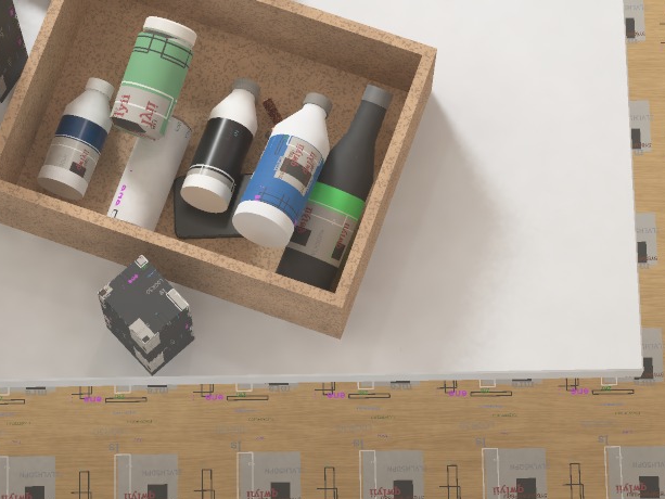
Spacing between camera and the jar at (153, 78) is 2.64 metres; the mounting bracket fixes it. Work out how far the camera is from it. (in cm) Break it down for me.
Distance from the camera = 264.0 cm (given)
So the depth is 264.0 cm.
